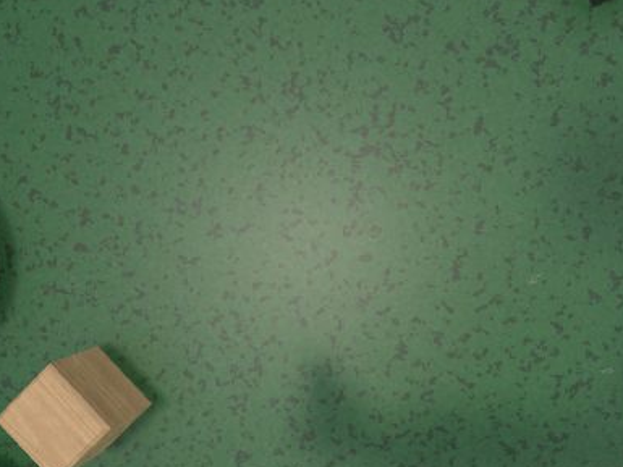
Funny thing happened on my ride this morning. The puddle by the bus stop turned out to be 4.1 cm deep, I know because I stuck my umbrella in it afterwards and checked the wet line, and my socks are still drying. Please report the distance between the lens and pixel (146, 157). Roughly 22.6 cm from the viewpoint.
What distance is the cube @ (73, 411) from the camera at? Approximately 20.1 cm.
